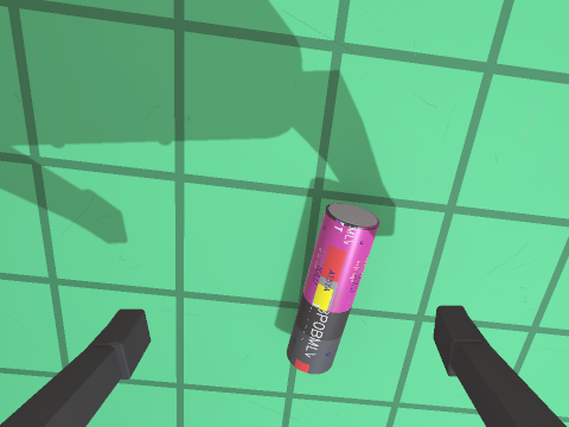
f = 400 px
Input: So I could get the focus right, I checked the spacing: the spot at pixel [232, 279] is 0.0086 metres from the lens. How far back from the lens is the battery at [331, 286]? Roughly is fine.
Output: Approx. 0.15 metres.
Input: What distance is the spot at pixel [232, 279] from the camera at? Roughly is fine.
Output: About 0.18 metres, going by the photo. Is 0.0086 metres a typo?
